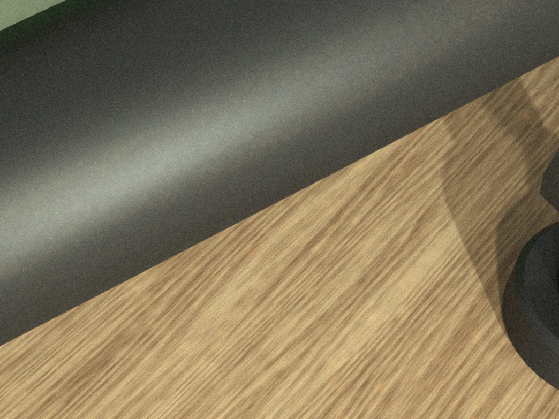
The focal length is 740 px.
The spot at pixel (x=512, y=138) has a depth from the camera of 47.4 cm.
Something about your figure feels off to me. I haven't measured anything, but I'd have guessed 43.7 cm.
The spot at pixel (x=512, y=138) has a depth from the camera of 47.4 cm.
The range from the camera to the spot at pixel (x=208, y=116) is 13.1 cm.
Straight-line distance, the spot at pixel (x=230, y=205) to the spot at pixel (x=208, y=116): 2 cm.
